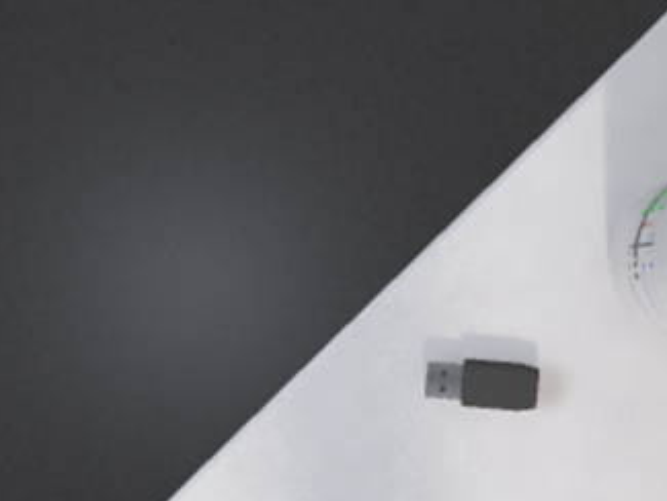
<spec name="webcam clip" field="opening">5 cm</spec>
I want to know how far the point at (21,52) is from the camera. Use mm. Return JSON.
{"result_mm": 1117}
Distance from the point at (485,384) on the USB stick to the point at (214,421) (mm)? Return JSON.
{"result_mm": 777}
